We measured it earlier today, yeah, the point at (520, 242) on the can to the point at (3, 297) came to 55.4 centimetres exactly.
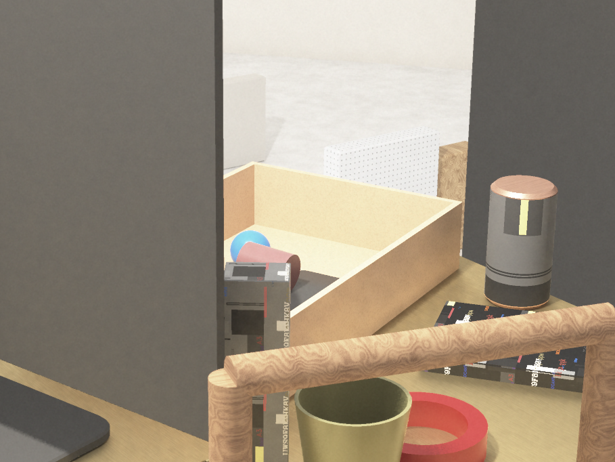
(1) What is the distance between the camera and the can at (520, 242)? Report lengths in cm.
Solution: It's 144 cm away.
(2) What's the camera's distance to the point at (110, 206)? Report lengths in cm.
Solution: The camera is 101.2 cm from the point at (110, 206).
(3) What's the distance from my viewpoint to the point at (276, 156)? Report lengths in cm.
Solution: 404.4 cm.
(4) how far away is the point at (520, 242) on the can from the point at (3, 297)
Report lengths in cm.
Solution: 55.4 cm, going by the figure you gave.
